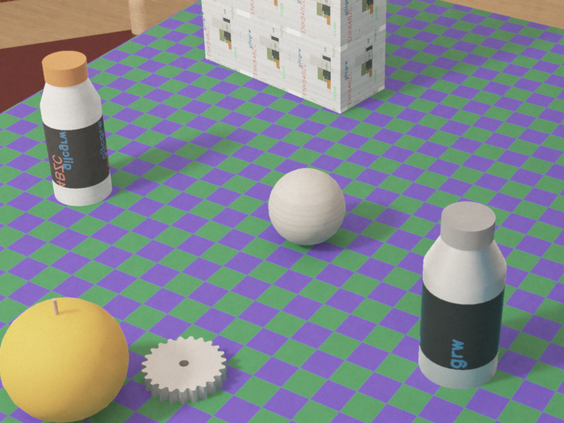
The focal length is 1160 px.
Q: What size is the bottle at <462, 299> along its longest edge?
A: approx. 11.4cm
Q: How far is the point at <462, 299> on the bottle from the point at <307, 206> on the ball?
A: approx. 16.3cm
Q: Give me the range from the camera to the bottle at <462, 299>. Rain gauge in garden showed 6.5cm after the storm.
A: approx. 64.5cm
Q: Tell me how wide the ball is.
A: approx. 5.1cm
